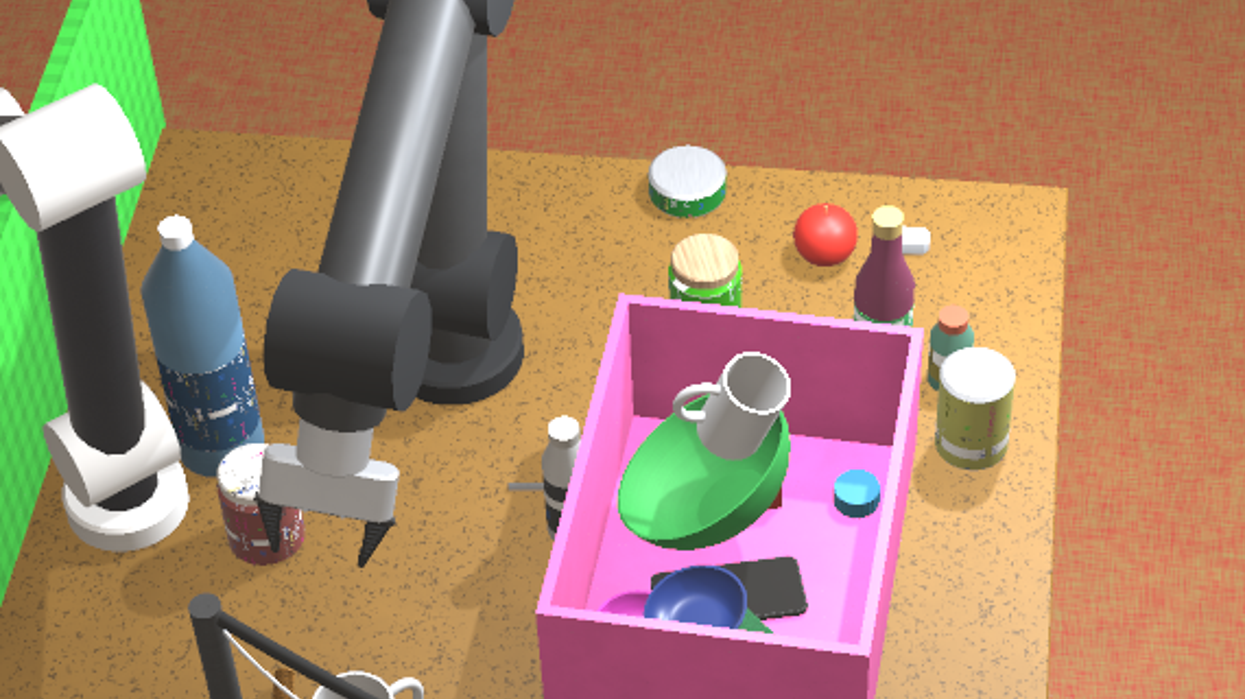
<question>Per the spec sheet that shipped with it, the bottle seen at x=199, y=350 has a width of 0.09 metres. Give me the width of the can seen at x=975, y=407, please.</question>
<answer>0.07 metres</answer>
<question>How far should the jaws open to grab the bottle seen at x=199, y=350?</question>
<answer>0.09 metres</answer>
